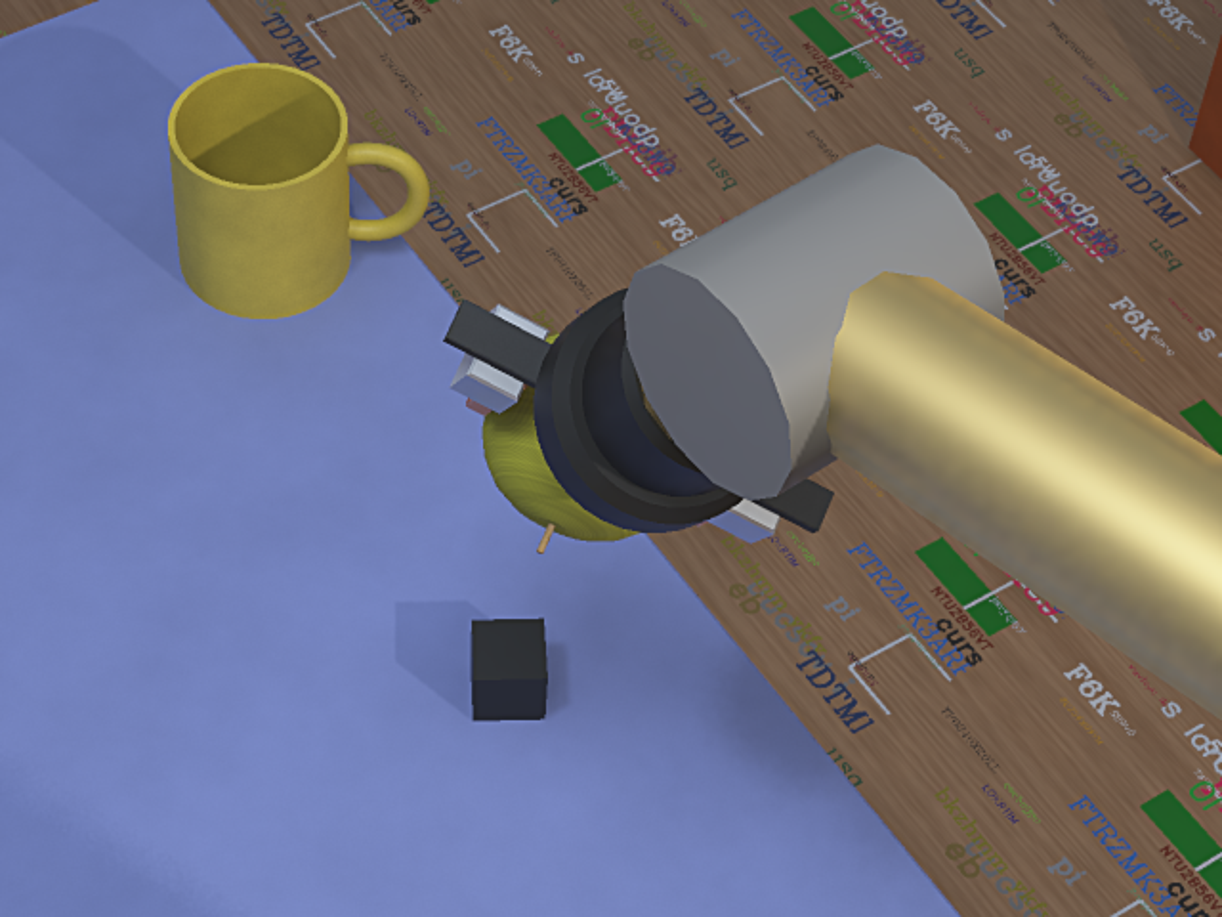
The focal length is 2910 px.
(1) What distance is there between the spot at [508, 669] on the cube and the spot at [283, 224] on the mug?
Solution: Around 24.1 cm, point to point.
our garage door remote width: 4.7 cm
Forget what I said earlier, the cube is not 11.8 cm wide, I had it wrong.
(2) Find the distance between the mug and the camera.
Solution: Around 129.4 cm.
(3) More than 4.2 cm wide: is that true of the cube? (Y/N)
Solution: N
